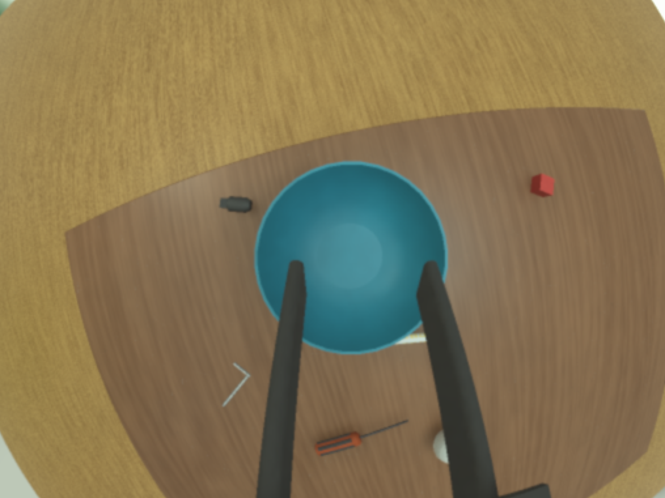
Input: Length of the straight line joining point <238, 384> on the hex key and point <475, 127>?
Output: ~18.5 inches
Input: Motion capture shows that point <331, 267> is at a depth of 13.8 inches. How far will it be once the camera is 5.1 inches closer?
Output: 8.7 inches
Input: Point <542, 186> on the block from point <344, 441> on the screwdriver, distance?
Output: ~16.8 inches
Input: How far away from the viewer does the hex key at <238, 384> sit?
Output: ~14.1 inches
